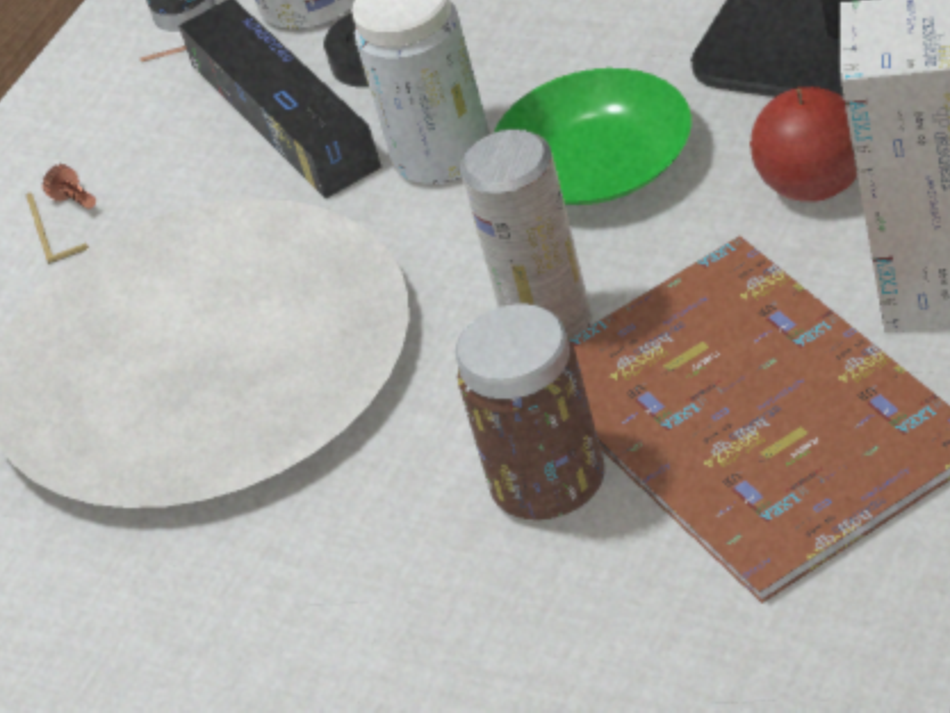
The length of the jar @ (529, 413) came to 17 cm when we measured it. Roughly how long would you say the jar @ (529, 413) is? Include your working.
Actual size ≈ 17.0 cm (from the question)
Answer: 17.0 cm
